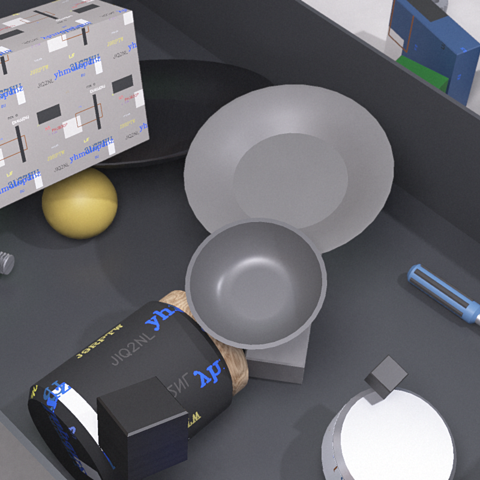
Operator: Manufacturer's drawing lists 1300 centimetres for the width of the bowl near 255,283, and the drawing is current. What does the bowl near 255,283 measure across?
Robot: I think there's been a mix-up: it looks like 9 centimetres, not 1300 centimetres.
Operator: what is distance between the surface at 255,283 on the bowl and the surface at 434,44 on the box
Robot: 33.6 centimetres.
